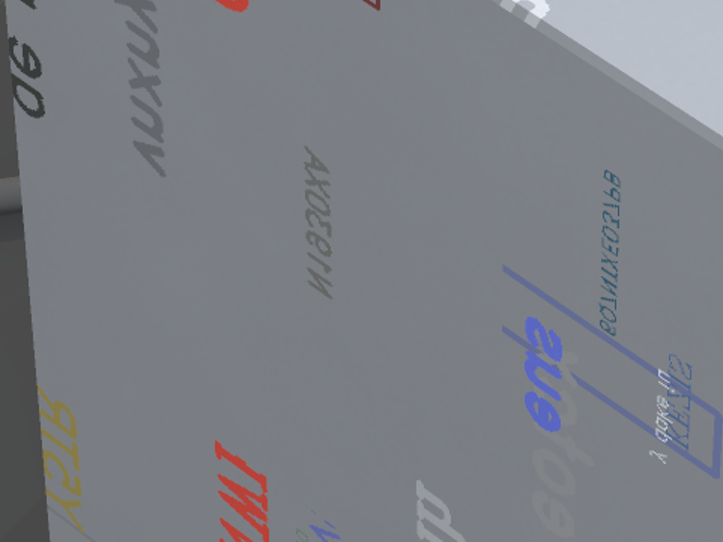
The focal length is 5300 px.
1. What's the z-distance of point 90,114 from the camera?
Approximately 595 millimetres.
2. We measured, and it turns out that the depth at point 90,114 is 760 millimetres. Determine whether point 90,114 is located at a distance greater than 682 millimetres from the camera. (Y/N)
Y.
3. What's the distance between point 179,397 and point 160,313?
Approximately 16 millimetres.
